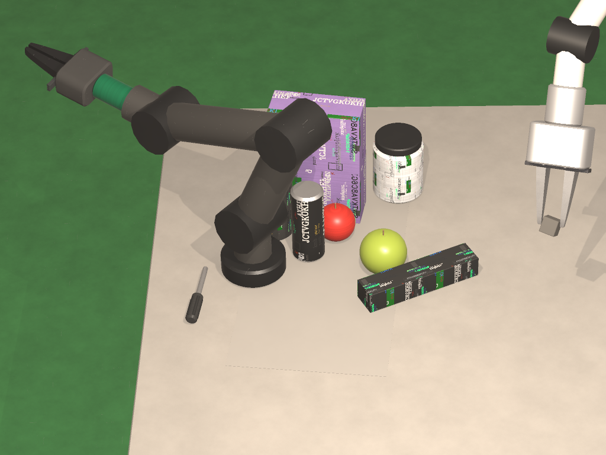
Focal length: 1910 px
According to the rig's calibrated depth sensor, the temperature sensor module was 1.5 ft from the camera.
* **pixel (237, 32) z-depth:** 16.5 ft
